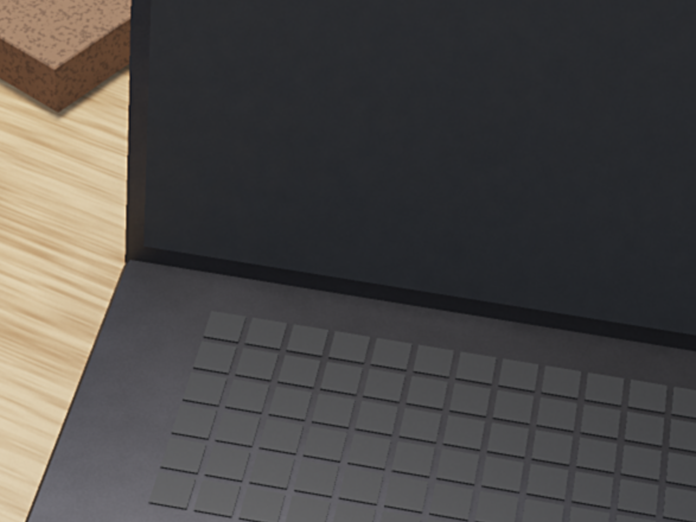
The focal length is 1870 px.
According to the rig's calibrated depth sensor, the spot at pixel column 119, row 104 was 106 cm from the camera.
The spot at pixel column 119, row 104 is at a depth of 106 cm.
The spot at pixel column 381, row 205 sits 91 cm from the camera.
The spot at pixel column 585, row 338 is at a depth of 93 cm.
